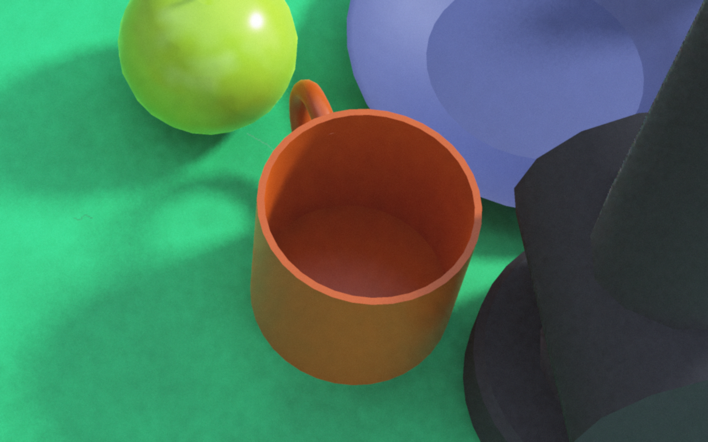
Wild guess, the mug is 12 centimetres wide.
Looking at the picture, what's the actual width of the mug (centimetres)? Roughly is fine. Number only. 9
